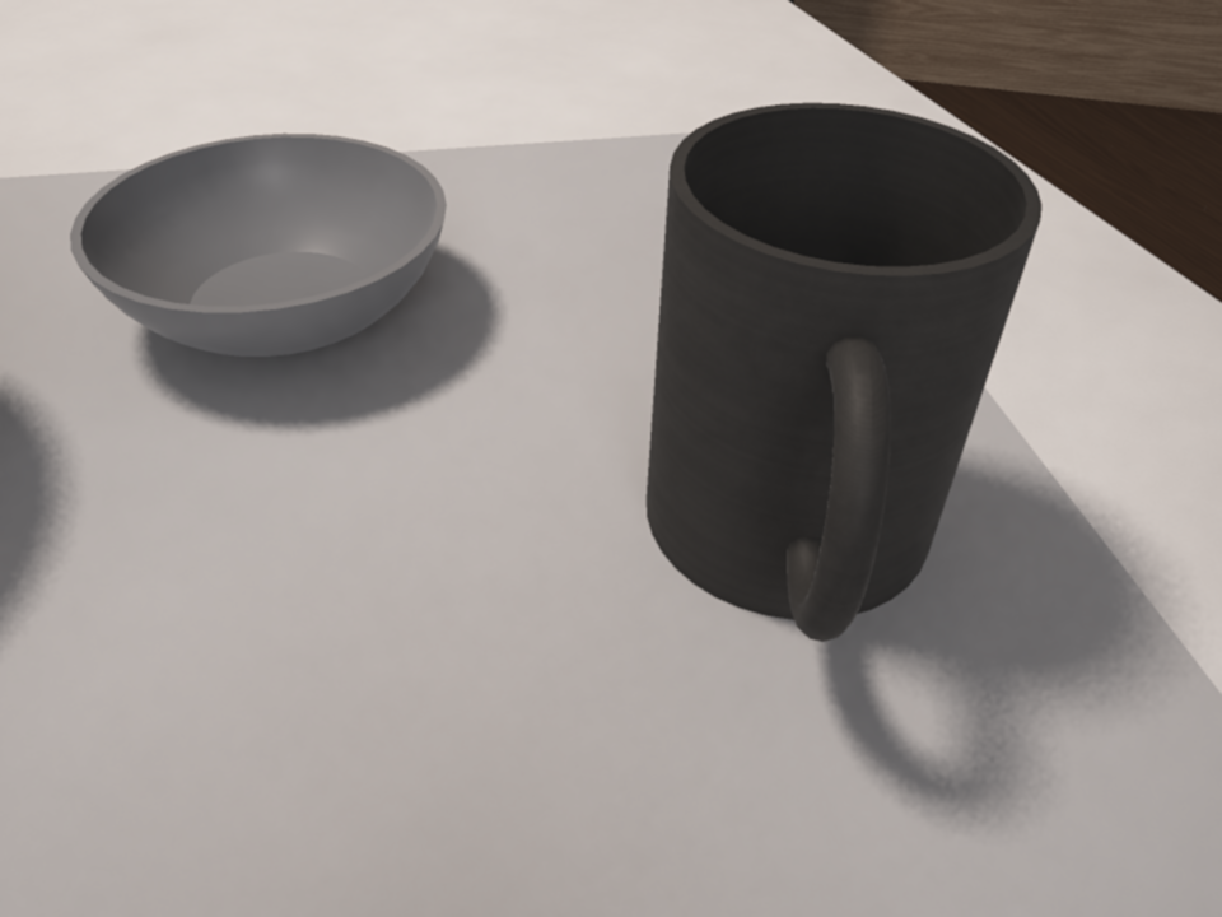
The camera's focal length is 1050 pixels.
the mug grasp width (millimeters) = 71
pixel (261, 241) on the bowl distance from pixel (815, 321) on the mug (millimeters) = 236
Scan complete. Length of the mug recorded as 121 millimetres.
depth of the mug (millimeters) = 196
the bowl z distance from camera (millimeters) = 362
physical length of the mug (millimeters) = 121
